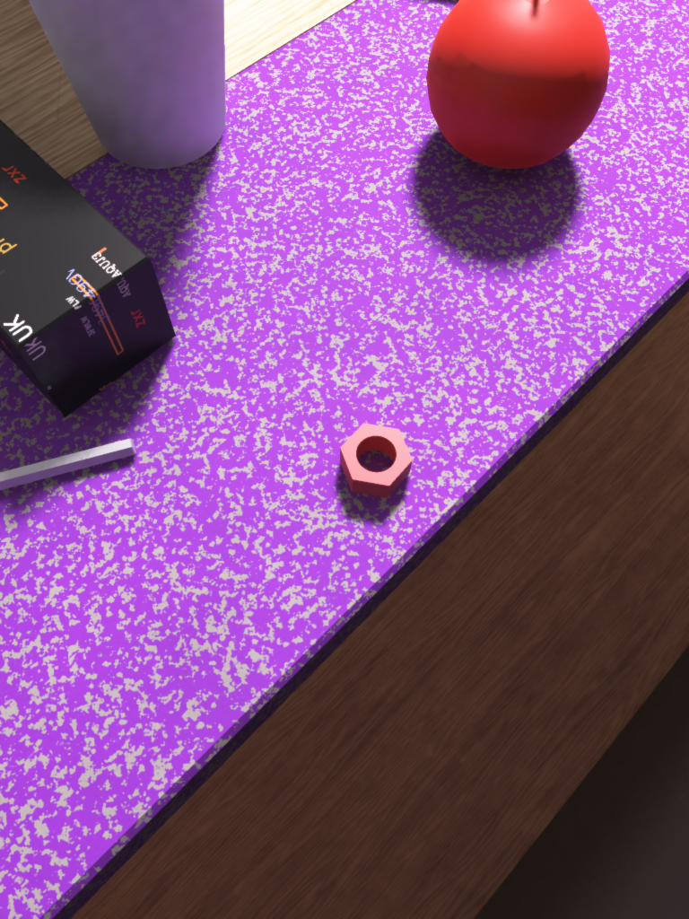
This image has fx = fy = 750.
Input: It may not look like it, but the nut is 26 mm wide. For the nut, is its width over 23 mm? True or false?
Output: true
